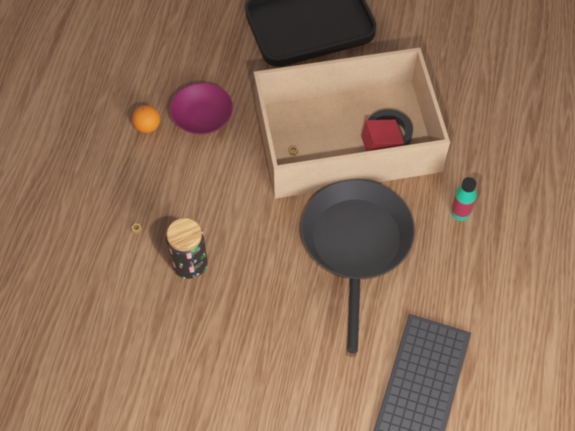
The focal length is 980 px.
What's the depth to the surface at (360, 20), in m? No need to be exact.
I'd say 2.4 meters.

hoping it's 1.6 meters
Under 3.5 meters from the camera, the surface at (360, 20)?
yes

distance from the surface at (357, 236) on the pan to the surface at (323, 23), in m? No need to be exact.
Straight line: 0.6 meters.

